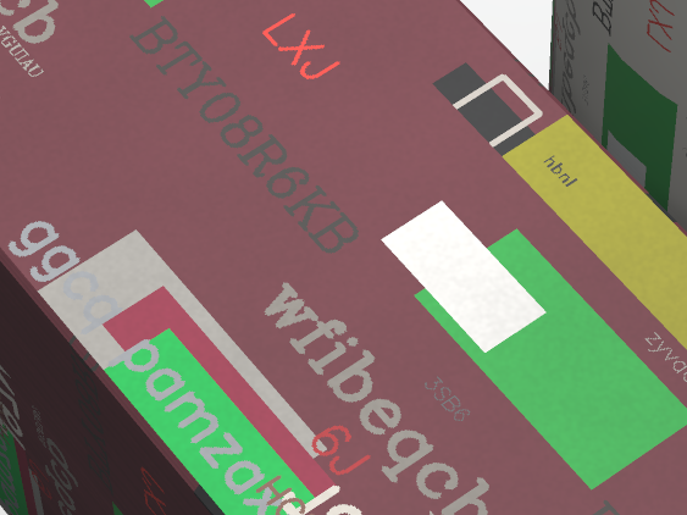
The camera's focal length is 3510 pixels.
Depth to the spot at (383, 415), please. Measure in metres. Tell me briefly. That's 0.38 m.
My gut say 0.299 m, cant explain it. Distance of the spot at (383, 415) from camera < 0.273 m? No
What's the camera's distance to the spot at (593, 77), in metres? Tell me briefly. Estimated at 0.393 m.
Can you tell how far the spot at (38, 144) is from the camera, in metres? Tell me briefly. Estimated at 0.4 m.
